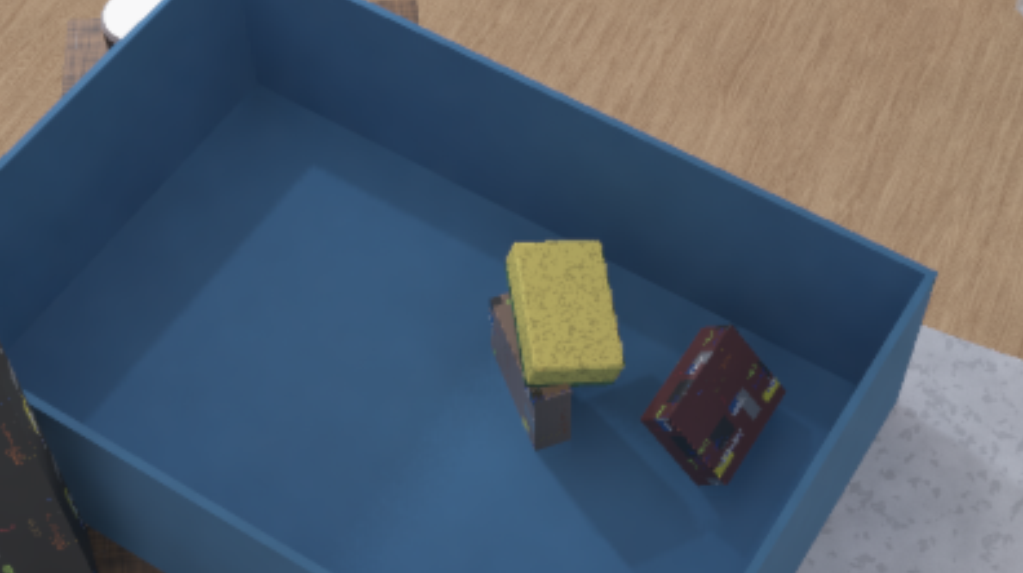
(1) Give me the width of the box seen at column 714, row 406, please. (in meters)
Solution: Approx. 0.08 m.
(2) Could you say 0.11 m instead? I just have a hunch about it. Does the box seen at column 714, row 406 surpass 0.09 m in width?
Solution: No.
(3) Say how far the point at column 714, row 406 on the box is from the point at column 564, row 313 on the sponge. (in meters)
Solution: Approx. 0.13 m.
